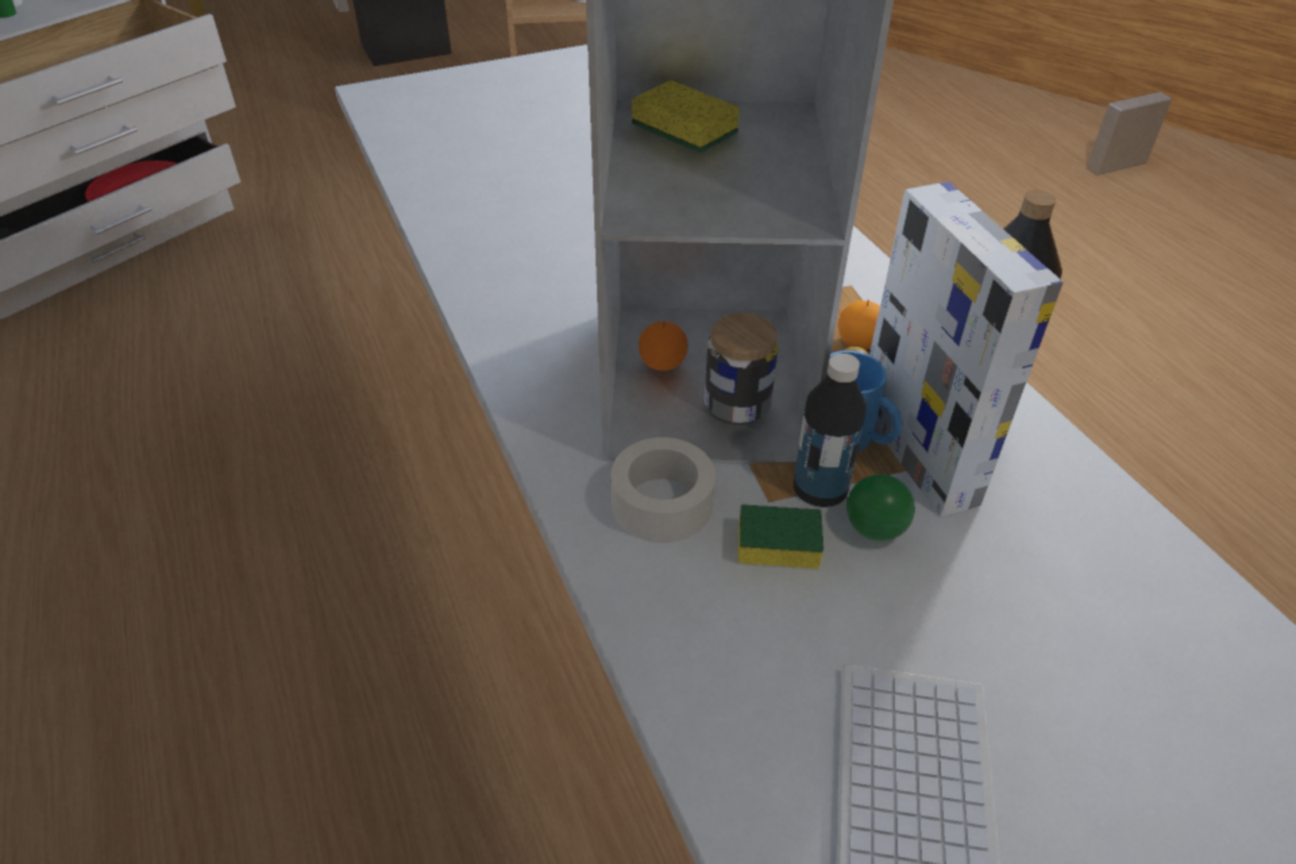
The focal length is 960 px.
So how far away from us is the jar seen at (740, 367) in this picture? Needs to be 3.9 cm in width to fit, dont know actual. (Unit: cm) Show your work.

Real span ≈ 8.1 cm
Edge pixels: (706, 365), (776, 370)
Span in the image = sqrt((776 - 706)^2 + (370 - 365)^2) = 70 px
Depth = focal length * real span / span in the image = 960 * 8.1 / 70 = 111.1 cm
